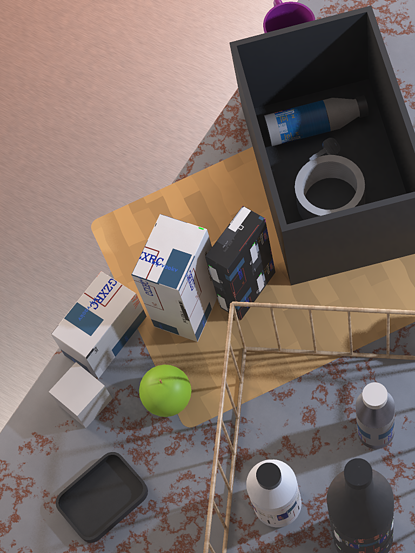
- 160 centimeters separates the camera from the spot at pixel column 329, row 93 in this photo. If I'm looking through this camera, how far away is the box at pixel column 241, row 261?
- 139 centimeters
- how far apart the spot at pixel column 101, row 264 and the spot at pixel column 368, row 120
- 96 centimeters
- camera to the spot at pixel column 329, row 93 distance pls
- 160 centimeters
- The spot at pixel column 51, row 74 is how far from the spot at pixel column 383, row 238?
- 134 centimeters
